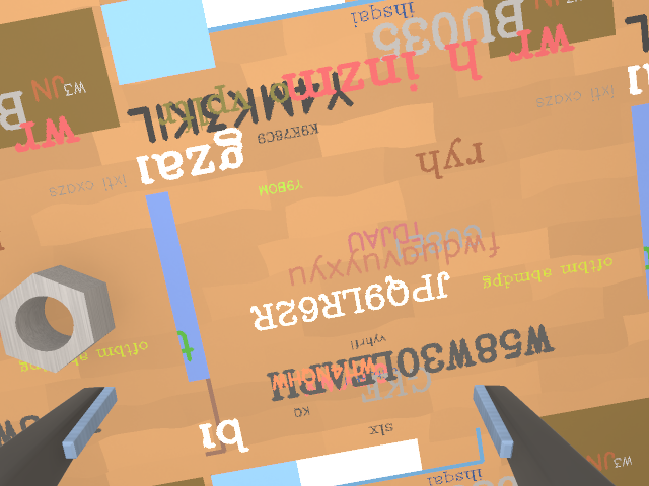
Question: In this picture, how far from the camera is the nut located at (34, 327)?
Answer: 7 inches

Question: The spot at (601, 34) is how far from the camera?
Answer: 7 inches

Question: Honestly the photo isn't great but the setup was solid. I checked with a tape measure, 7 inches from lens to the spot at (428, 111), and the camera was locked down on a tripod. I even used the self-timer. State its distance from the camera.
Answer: 7 inches

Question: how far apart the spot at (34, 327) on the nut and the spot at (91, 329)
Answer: 1 inch

